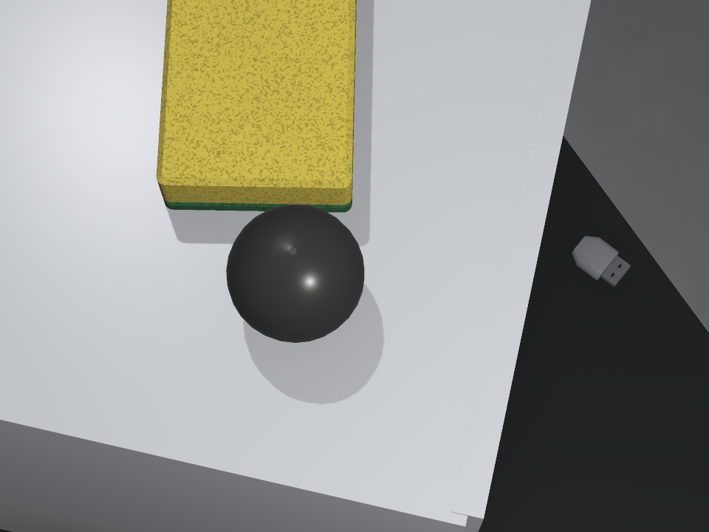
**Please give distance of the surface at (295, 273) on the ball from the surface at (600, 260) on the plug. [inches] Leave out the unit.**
15.2

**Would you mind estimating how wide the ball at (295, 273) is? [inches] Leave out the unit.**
1.6

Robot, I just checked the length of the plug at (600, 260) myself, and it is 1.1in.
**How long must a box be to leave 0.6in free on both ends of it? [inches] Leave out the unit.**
2.3

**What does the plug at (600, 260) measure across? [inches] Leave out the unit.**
0.7

